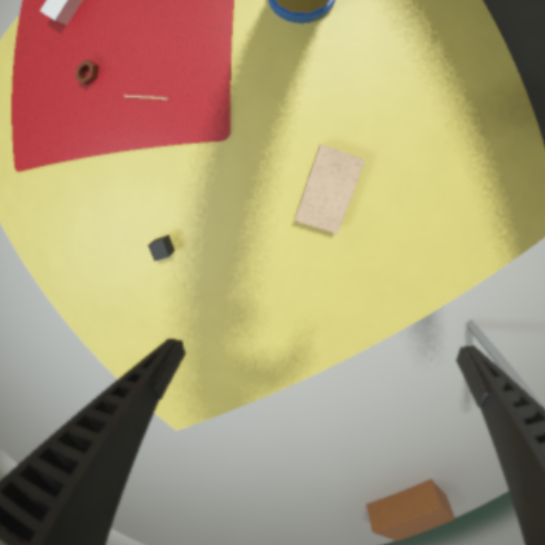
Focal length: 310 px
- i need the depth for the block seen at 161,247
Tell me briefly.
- I'd estimate 41.8 cm.
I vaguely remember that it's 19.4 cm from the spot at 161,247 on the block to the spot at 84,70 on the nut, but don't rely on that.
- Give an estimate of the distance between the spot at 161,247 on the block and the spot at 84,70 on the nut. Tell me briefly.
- Estimated: 29.6 cm.
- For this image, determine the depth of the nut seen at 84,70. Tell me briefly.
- It's about 33.3 cm away.
